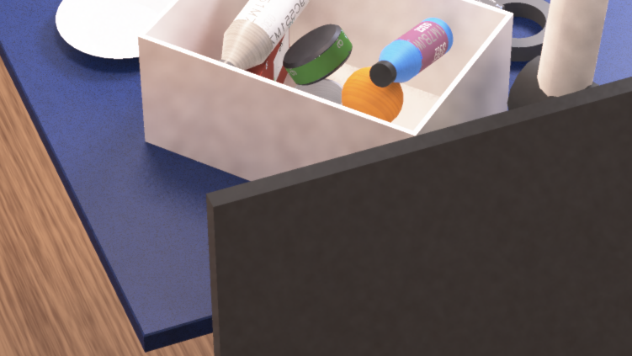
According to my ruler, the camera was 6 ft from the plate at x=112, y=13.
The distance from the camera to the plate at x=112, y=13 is 6 ft.
